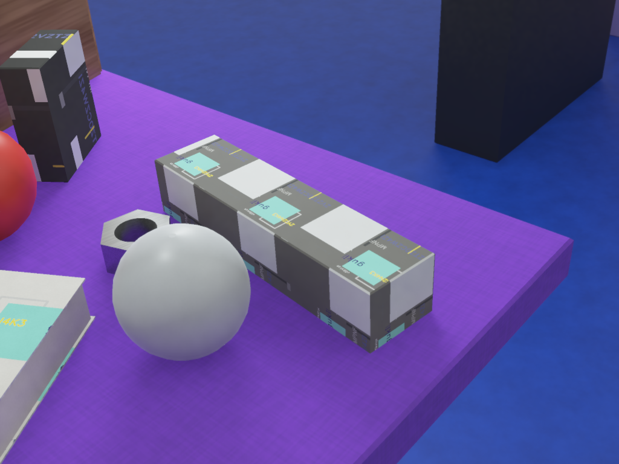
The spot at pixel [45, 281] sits 0.409 metres from the camera.
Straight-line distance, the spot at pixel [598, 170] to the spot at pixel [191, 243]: 1.735 metres.
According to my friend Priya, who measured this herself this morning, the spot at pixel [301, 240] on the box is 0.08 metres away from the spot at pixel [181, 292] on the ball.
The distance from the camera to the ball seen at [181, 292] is 0.355 metres.
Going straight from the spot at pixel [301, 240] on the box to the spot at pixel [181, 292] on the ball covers 0.08 metres.
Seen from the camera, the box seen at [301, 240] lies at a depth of 0.41 metres.
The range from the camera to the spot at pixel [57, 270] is 0.464 metres.
